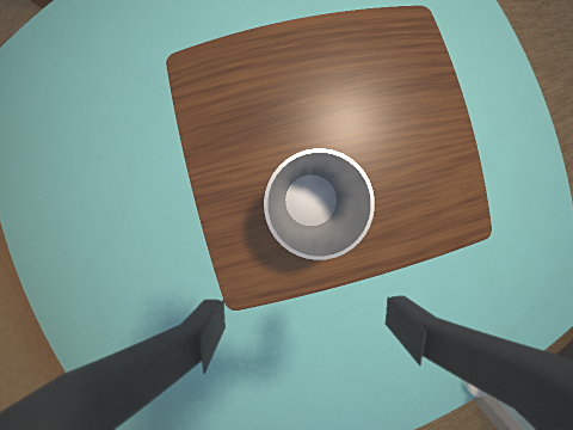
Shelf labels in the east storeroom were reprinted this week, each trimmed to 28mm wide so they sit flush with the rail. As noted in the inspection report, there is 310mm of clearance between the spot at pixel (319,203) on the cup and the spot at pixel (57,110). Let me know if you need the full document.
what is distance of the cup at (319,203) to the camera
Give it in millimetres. The camera depth at the cup at (319,203) is 267mm.
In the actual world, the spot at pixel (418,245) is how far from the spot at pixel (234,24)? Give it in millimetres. The spot at pixel (418,245) and the spot at pixel (234,24) are 282mm apart.
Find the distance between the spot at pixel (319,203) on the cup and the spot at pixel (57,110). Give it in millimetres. The vector from the spot at pixel (319,203) on the cup to the spot at pixel (57,110) has a length of 310mm.
